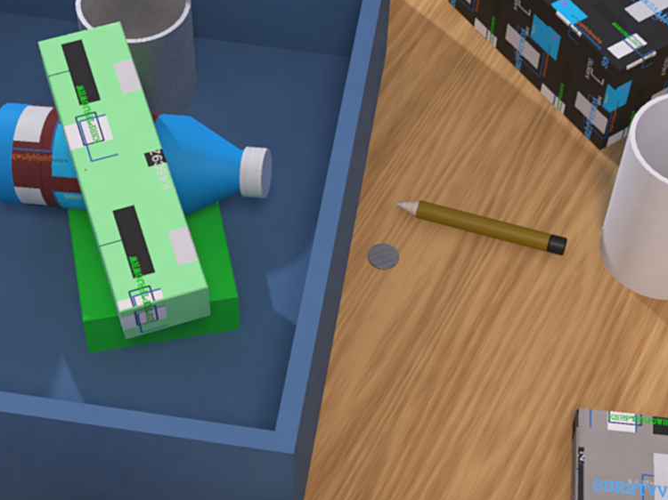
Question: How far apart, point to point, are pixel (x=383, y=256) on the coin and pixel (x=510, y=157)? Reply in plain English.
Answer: Somewhere around 4.9 in.

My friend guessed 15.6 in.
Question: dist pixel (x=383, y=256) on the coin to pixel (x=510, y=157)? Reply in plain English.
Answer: ~4.9 in

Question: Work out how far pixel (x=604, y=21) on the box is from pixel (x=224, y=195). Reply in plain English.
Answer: Just about 11.2 in.

